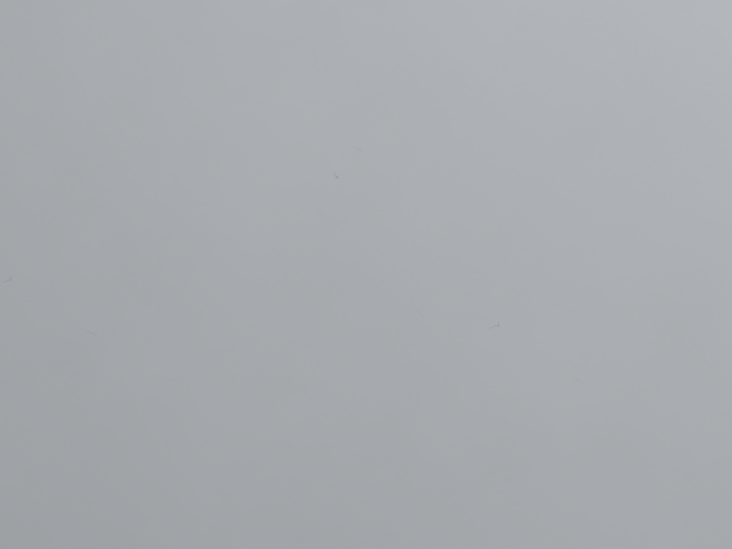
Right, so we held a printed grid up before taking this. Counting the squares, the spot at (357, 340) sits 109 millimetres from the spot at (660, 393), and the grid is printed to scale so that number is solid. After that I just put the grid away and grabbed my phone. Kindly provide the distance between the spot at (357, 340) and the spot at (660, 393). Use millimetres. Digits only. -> 109
